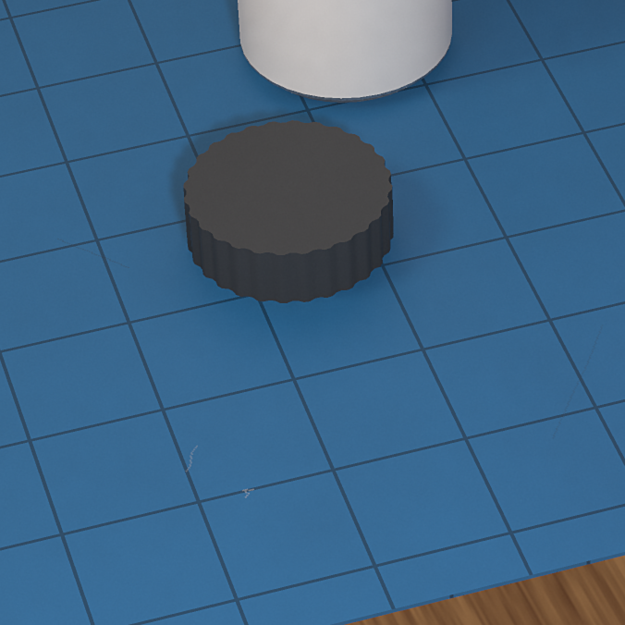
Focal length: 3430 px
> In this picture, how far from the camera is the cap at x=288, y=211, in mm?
985
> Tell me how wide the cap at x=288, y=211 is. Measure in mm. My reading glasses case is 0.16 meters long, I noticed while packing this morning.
60
